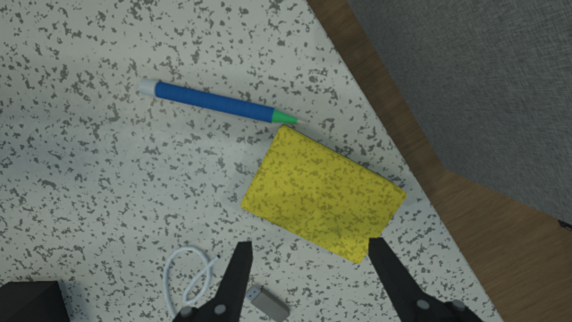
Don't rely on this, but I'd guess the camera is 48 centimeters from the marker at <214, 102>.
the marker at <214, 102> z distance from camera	18.5 centimeters
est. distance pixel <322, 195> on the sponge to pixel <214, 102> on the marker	10.7 centimeters
